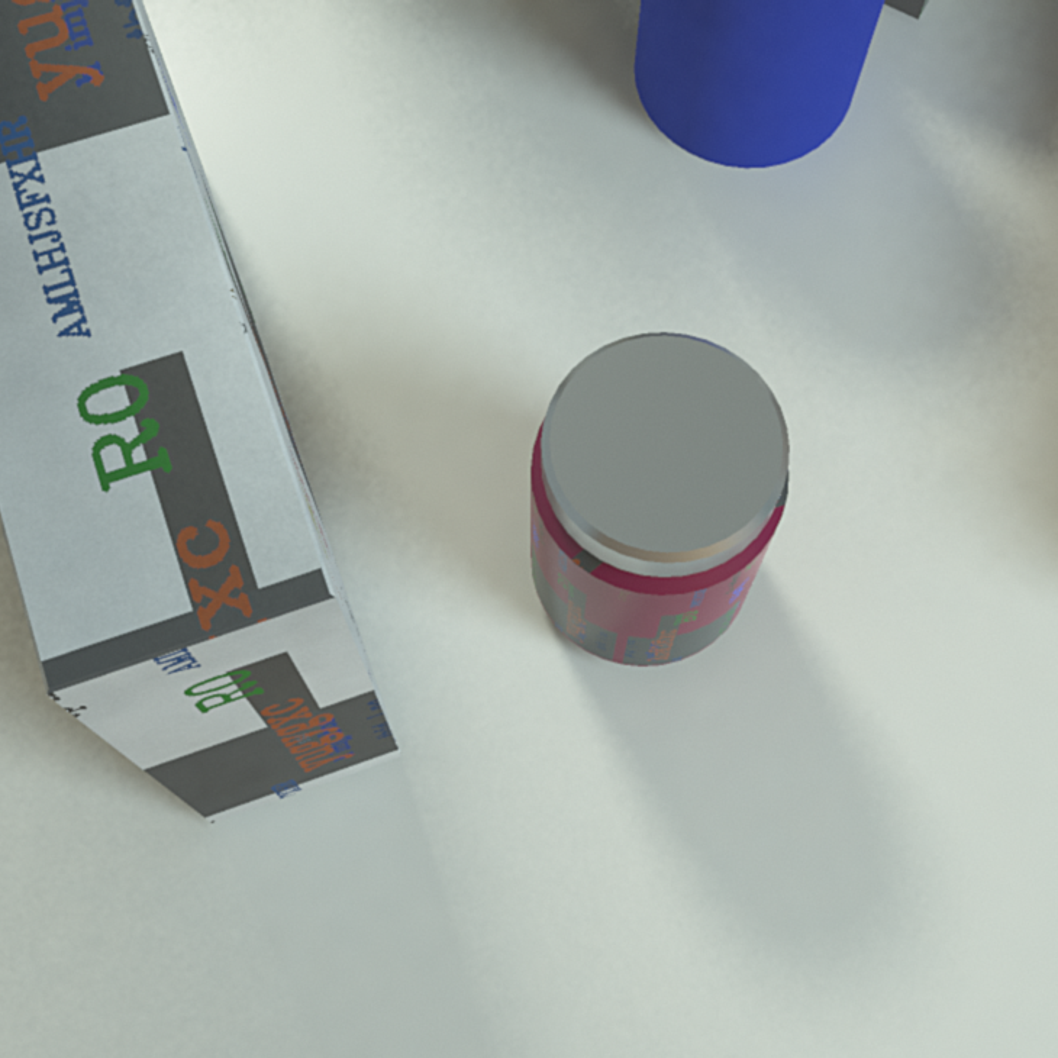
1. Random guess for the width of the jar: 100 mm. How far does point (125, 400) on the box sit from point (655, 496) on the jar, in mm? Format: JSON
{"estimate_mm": 128}
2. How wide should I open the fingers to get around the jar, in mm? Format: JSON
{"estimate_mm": 64}
